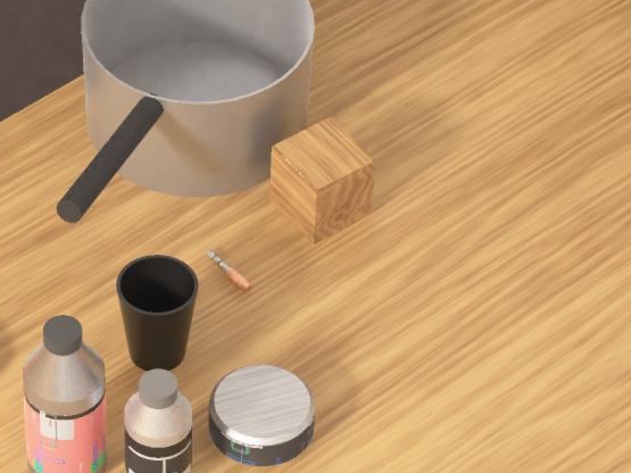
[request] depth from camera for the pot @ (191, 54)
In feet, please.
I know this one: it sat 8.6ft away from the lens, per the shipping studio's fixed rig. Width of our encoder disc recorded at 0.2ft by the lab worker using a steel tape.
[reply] 8.6ft
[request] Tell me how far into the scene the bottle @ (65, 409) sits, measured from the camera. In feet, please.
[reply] 7.4ft
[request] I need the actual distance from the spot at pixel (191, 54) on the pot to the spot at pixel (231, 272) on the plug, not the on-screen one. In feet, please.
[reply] 0.8ft
